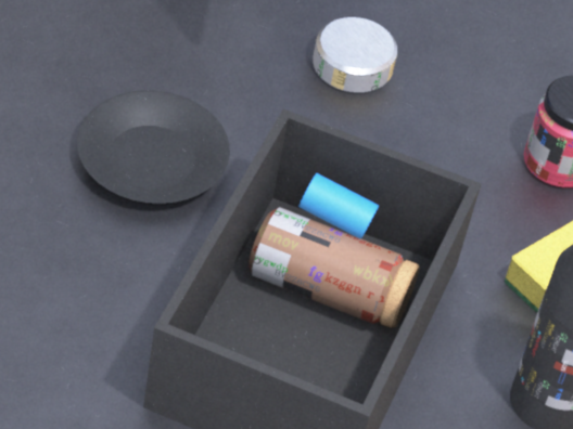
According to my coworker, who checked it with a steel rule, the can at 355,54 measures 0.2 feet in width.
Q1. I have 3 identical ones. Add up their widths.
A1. 0.6 feet.

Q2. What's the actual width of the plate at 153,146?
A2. About 0.4 feet.

